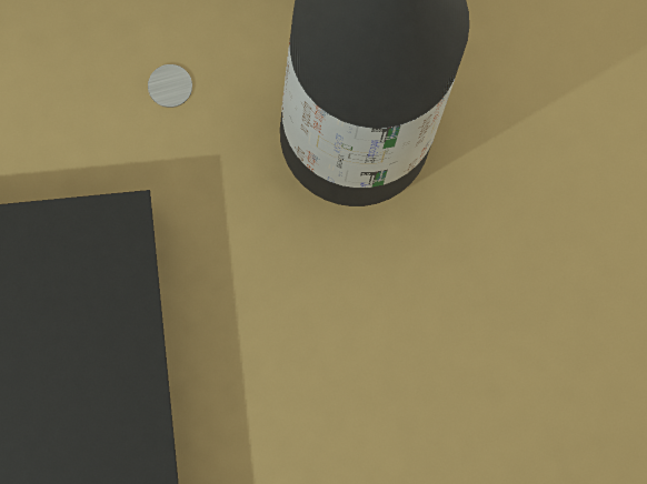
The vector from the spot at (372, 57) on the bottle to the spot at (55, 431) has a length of 260 mm.
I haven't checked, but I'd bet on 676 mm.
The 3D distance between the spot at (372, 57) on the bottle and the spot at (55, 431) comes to 260 mm.
